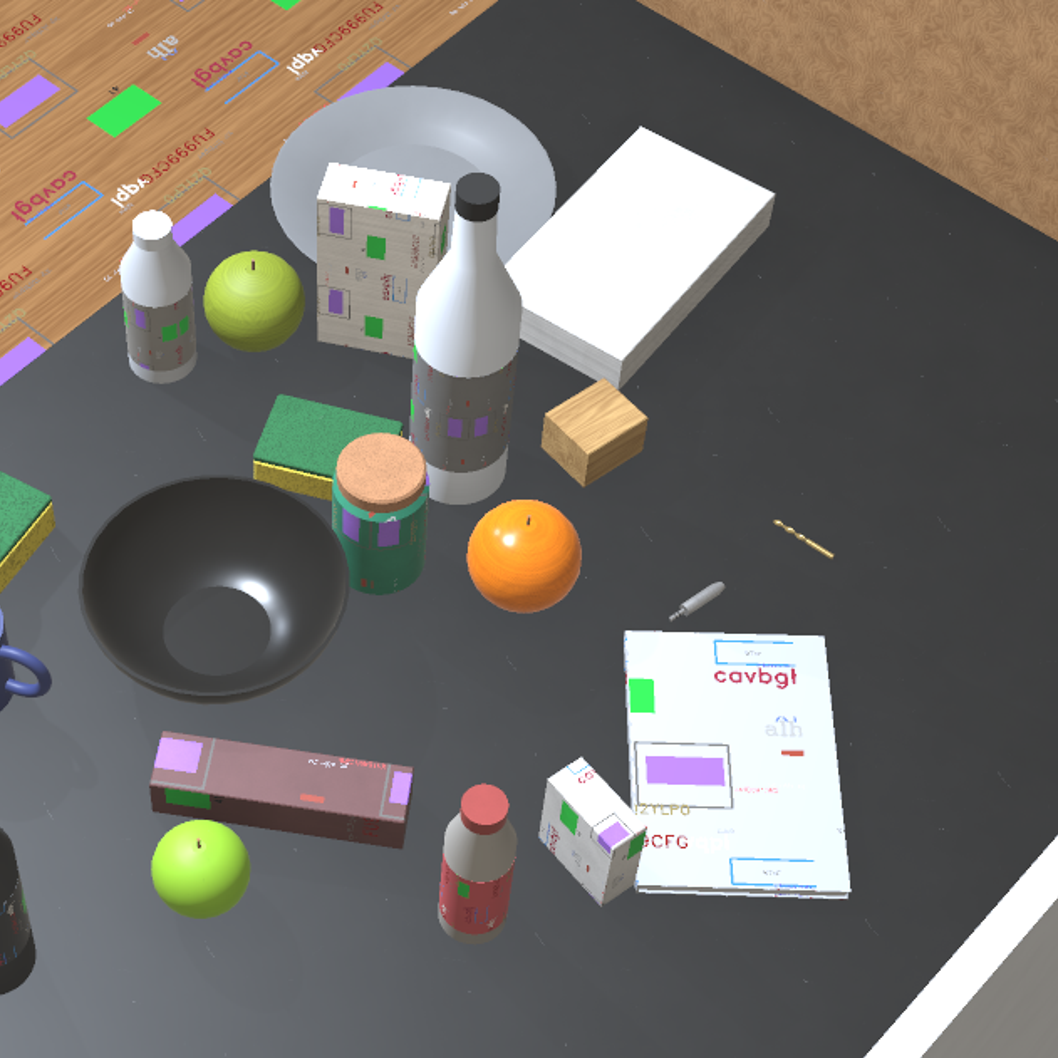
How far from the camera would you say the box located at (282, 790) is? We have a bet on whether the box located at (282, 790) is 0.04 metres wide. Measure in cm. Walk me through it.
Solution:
True size ≈ 5.5 cm
Edges: (275, 828), (286, 750)
Size in pixels = √((286 − 275)² + (828 − 750)²) = 79 px
Focal length ≈ 2360 px
Depth = focal length × true size ÷ size in pixels = 2360 × 5.5 ÷ 79 = 164.3 cm
